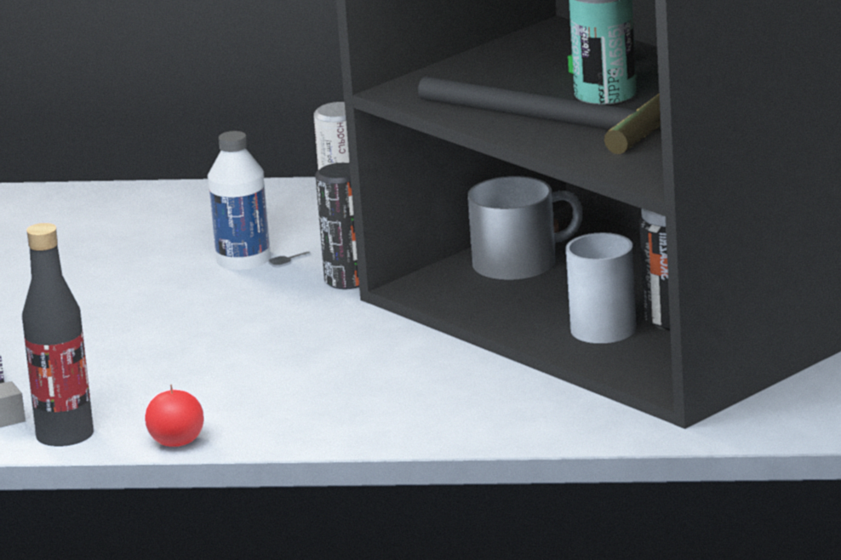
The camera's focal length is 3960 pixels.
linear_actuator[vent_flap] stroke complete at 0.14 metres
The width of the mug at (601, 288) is 0.07 metres.
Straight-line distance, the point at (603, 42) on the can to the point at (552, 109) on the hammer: 0.09 metres.
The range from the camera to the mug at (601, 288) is 4.17 metres.
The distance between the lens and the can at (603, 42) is 4.15 metres.
